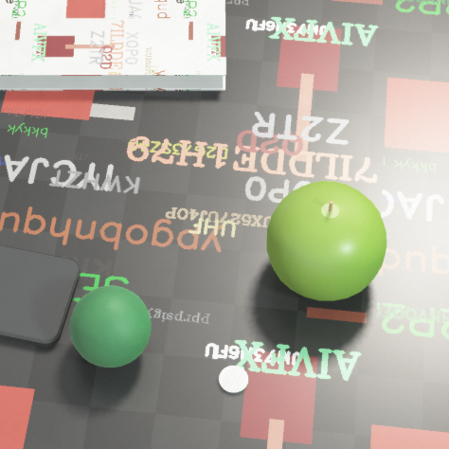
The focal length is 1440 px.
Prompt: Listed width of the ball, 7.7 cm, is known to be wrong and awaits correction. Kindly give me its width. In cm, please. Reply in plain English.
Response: In reality, the ball is 5.3 cm wide.

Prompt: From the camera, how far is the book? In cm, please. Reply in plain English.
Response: The distance from the camera to the book is 114.5 cm.

